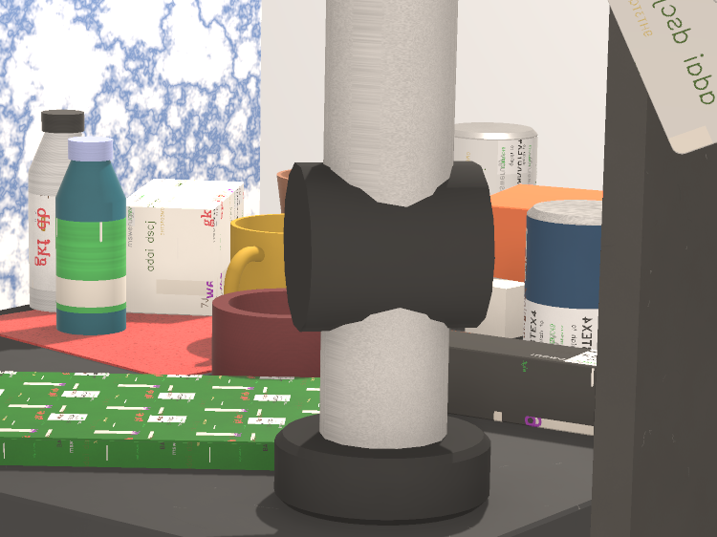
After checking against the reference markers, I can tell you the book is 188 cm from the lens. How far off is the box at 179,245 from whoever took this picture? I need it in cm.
234 cm
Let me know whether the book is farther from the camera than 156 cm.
yes
